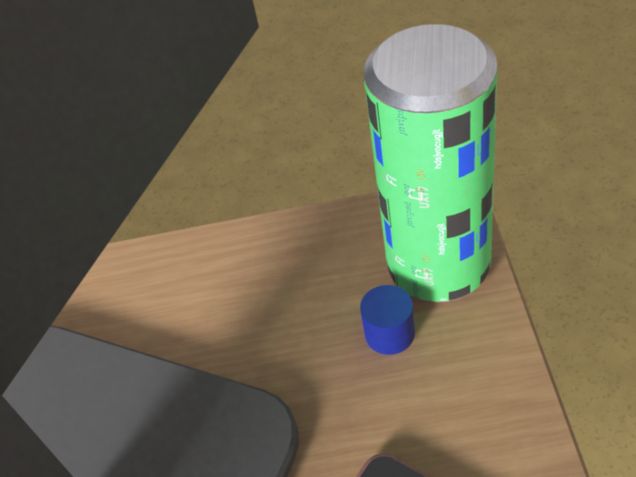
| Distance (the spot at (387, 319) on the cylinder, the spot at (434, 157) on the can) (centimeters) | 8.8 |
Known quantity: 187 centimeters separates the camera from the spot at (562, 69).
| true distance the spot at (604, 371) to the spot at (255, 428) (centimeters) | 113.4 |
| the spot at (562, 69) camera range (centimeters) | 187 |
